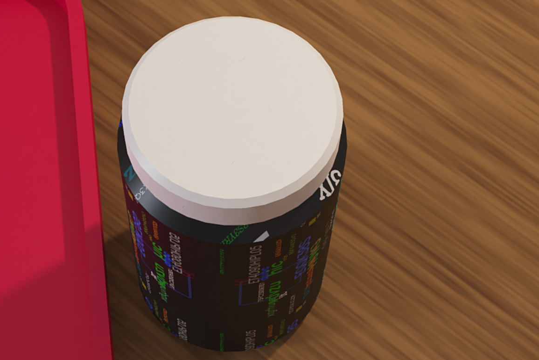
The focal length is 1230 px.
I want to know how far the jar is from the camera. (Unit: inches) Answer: I'd say 13.5 in.
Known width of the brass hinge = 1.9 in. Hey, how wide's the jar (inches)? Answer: Probably around 2.6 in.
